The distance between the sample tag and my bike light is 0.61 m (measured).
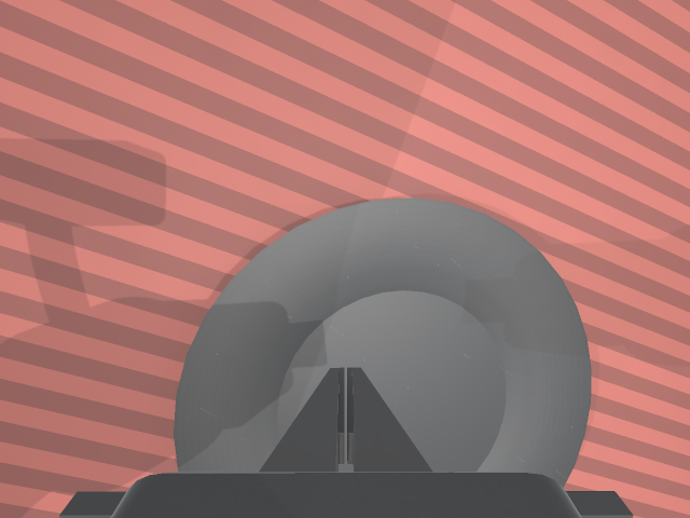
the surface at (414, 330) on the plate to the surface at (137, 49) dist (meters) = 0.21
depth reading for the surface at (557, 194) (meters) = 0.234
